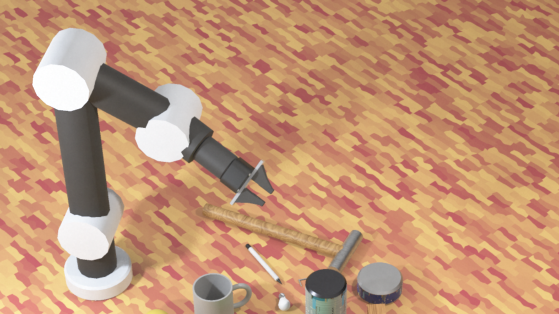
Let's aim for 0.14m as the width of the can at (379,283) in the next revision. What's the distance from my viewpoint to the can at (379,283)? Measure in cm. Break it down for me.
Actual span ≈ 8.3 cm
Edges: (357, 282), (402, 284)
Apparent span = √((402 − 357)² + (284 − 282)²) = 45 px
Focal length ≈ 1480 px
Distance = focal length × actual span / apparent span = 1480 × 8.3 / 45 = 273.0 cm
